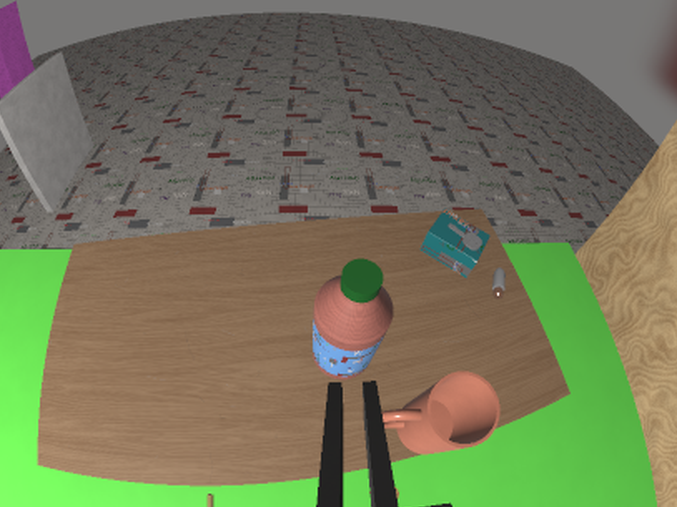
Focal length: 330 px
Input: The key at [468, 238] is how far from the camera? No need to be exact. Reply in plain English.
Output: About 42 cm.
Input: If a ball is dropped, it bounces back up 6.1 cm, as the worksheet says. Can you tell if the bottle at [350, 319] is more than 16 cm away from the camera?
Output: yes
